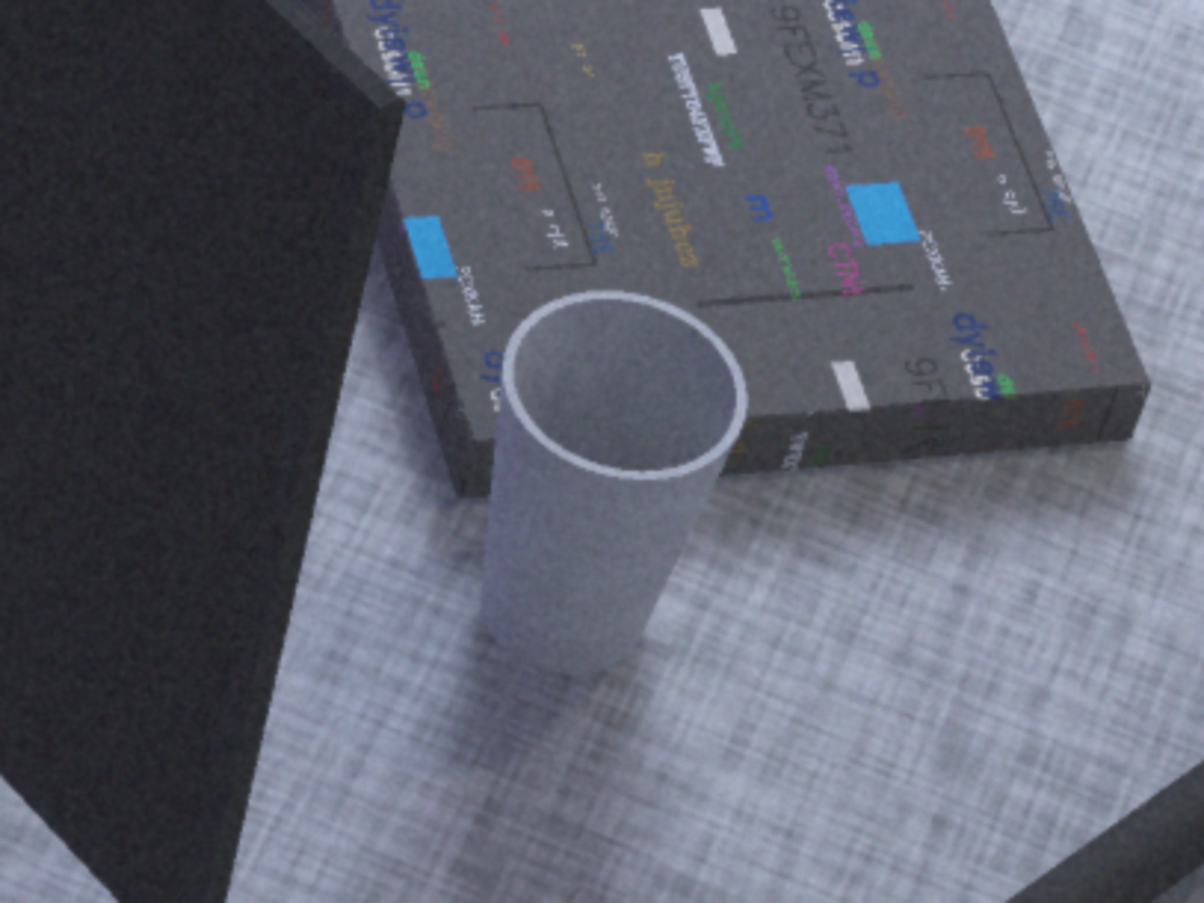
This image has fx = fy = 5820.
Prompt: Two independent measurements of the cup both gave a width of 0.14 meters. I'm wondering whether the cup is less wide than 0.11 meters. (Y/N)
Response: N

